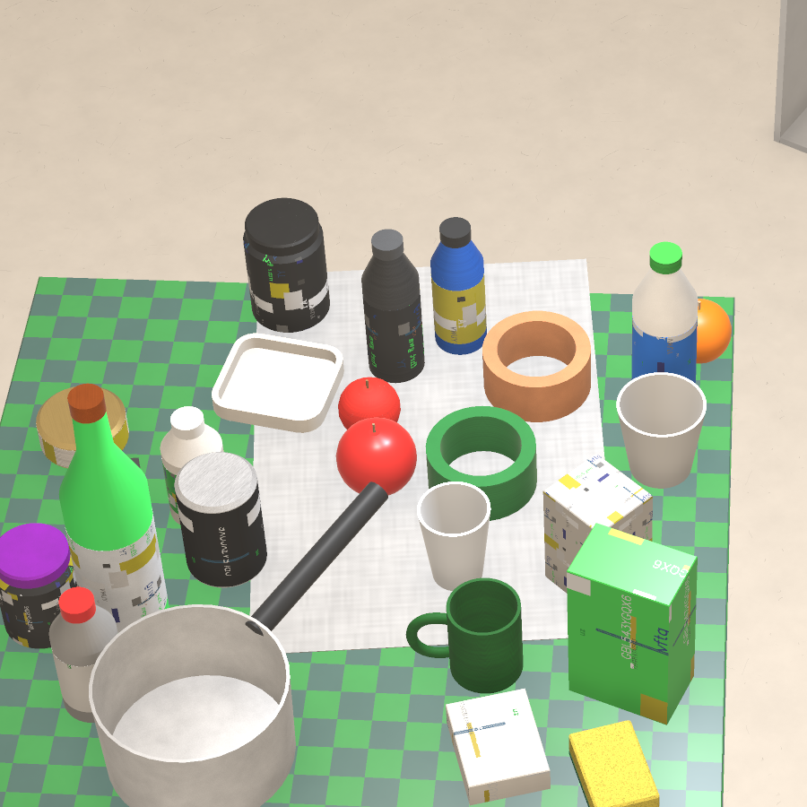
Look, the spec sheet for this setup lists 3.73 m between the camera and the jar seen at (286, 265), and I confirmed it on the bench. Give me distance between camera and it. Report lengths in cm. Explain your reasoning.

Depth = 373.0 cm (your figure)
There's nothing to calculate: the depth is 373.0 cm.
